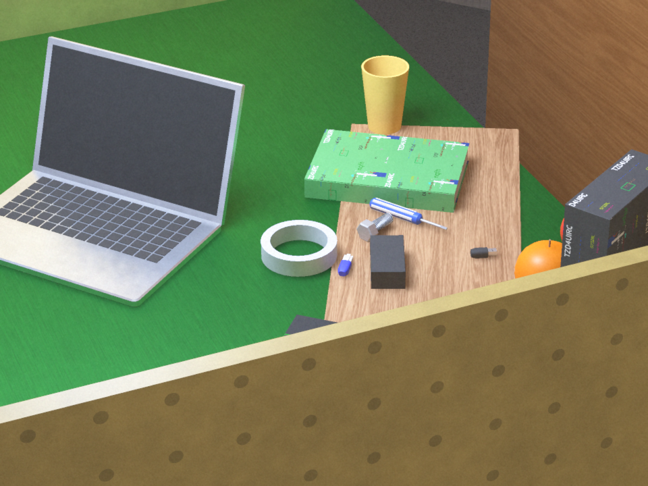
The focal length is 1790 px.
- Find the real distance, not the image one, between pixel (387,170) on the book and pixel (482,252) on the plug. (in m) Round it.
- 0.2 meters
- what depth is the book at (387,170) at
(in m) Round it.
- 2.5 meters
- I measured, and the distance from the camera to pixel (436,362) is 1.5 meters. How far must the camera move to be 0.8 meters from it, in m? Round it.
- 0.7 meters
